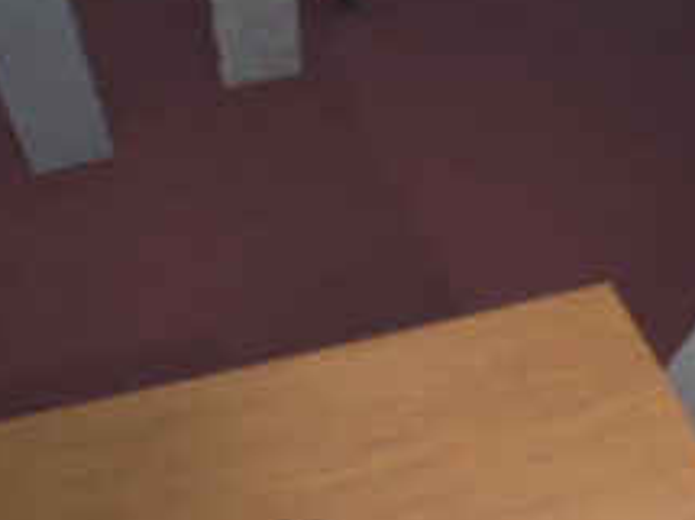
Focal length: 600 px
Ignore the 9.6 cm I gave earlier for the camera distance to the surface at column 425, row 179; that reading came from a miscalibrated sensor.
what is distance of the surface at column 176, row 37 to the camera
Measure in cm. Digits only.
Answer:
229.9
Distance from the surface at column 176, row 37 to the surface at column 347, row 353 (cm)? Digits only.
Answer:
225.2
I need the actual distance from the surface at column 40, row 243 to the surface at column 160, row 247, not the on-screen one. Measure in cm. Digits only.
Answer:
36.1
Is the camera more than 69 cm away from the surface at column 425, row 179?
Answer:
Yes.
